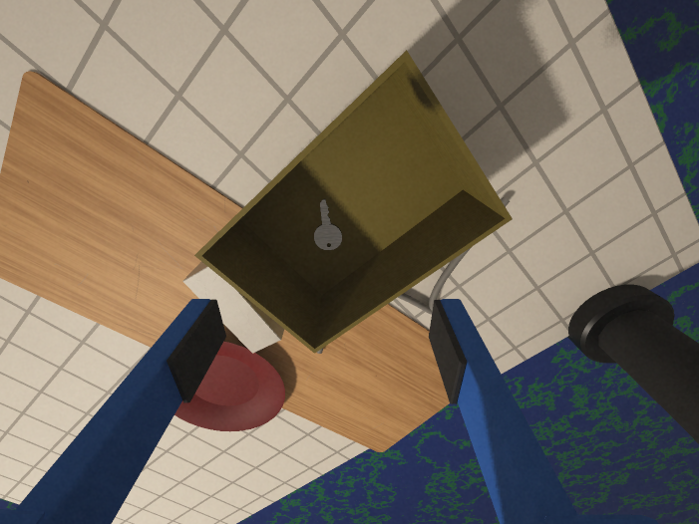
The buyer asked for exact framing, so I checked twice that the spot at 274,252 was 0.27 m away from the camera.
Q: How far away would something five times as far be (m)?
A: 1.35
